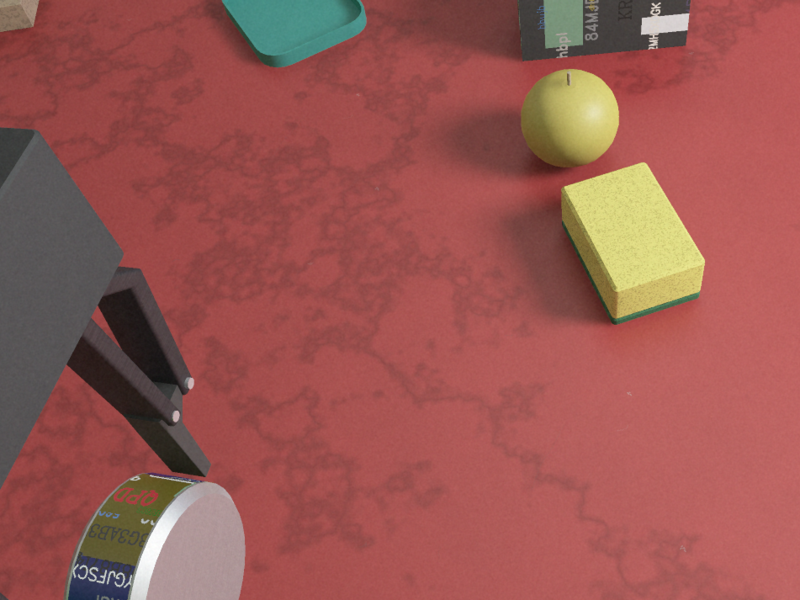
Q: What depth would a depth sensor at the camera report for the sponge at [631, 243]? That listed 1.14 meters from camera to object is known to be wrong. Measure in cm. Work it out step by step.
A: Real span ≈ 6.7 cm
Opposite edges: (582, 266), (679, 218)
Apparent span = √((679 - 582)² + (266 - 218)²) = 108 px
Focal length ≈ 1010 px
Depth = focal length × real span / apparent span = 1010 × 6.7 / 108 = 62.7 cm
